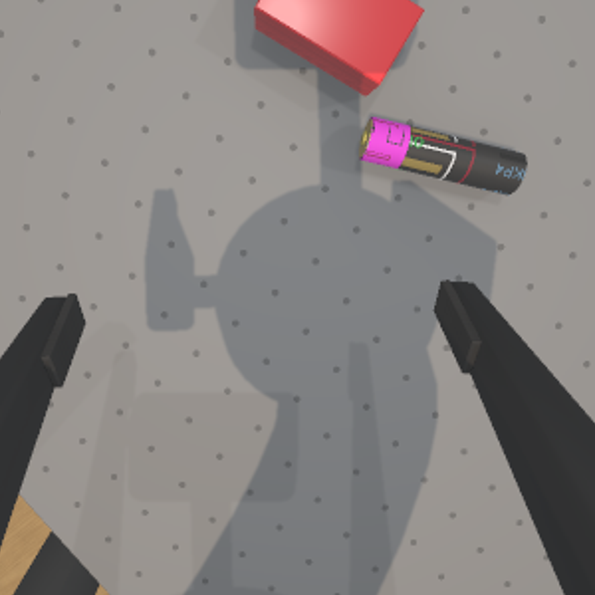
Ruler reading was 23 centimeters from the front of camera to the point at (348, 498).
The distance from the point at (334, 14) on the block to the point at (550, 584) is 26.3 centimeters.
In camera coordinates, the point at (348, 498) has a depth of 23 centimeters.
